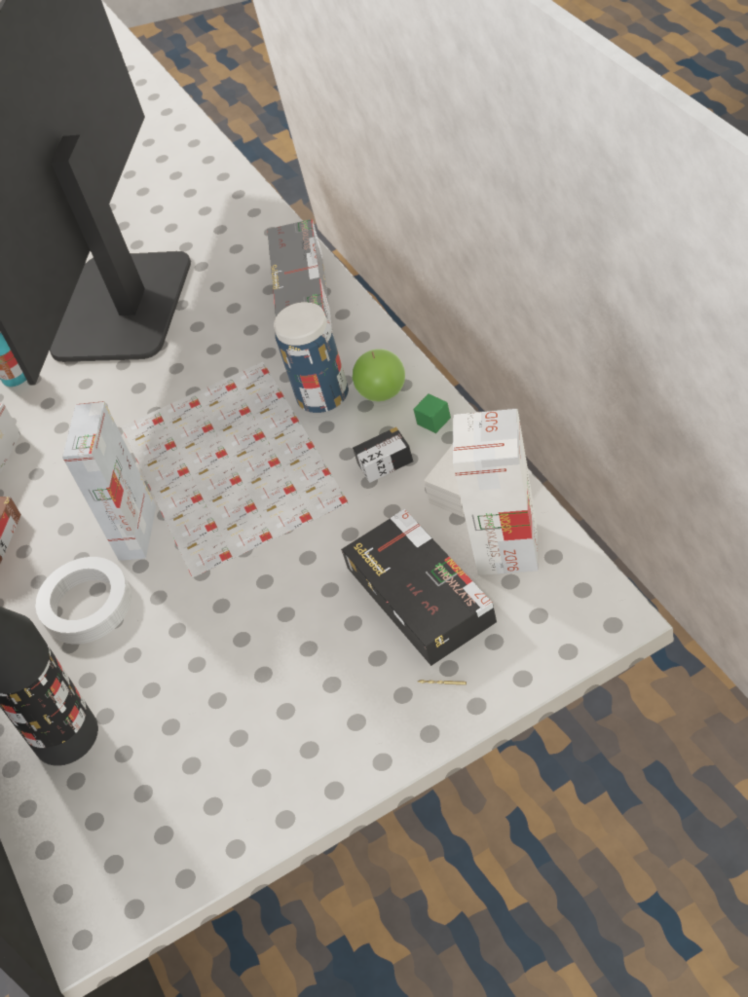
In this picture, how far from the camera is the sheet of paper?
178 centimeters

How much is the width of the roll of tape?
11 centimeters

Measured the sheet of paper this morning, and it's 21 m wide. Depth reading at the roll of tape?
163 centimeters

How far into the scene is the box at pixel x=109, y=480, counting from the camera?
161 centimeters

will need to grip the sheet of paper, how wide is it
Roughly 21 centimeters. The 21 m figure must have the wrong number or unit.

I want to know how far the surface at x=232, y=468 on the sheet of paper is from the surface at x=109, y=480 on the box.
21 centimeters

